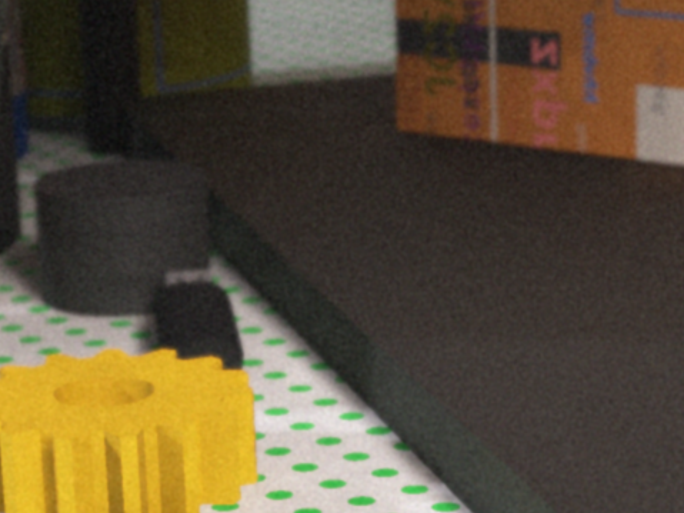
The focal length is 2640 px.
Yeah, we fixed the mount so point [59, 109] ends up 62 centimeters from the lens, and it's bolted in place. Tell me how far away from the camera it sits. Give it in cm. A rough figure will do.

62

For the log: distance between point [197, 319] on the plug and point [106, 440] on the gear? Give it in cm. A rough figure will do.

7

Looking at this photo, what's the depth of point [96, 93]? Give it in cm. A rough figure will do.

60

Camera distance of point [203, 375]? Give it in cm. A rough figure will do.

39

